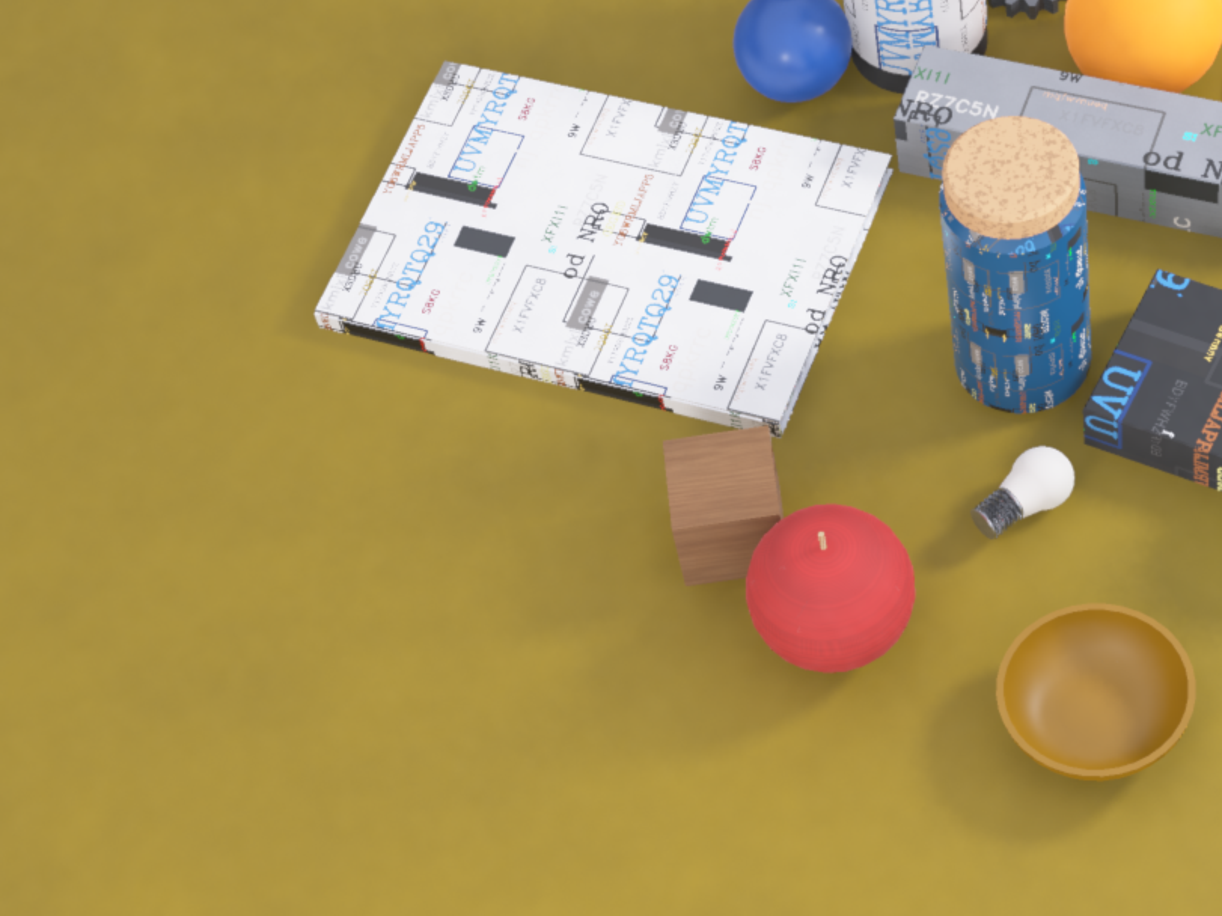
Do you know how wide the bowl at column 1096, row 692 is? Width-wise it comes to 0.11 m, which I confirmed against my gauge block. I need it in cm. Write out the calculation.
Physical size ≈ 11.0 cm (from the question)
No estimate is needed, so the answer is 11.0 cm.
